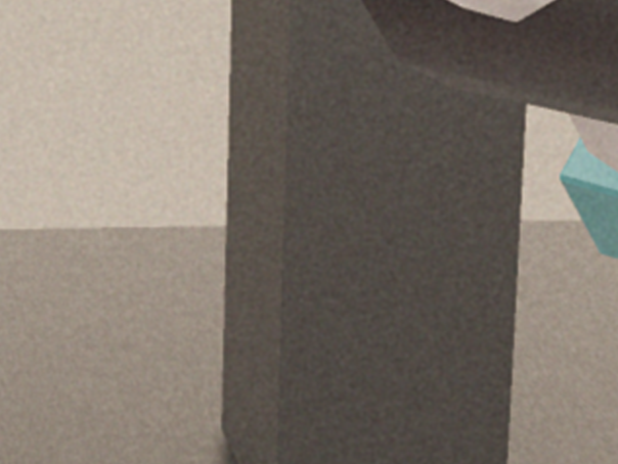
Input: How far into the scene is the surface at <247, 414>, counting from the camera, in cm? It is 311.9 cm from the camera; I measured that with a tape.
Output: 311.9 cm
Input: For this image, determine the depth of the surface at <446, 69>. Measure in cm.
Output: 55.8 cm
